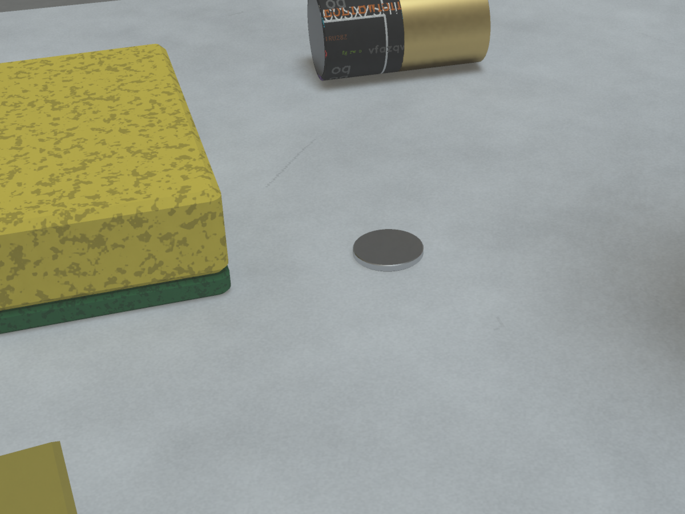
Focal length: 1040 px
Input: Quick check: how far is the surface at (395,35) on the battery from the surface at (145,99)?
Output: 10.7 centimetres.
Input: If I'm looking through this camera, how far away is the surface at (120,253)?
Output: 24.9 centimetres.
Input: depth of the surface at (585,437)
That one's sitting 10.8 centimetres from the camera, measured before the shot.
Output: 10.8 centimetres.
